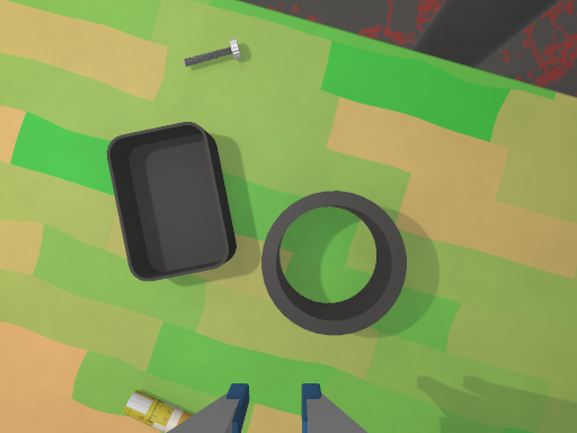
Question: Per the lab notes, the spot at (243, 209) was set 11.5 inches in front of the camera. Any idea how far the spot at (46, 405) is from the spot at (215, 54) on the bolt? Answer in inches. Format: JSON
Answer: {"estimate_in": 12.2}

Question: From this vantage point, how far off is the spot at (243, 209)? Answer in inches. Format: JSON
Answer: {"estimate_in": 11.5}

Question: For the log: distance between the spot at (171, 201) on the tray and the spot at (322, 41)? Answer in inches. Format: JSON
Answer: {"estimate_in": 6.8}

